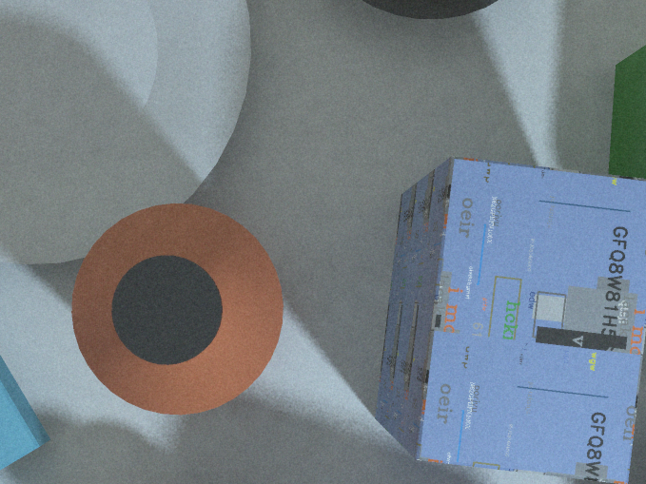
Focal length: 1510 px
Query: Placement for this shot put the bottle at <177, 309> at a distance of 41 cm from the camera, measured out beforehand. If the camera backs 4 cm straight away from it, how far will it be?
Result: 45 cm
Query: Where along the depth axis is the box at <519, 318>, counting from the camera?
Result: 43.3 cm
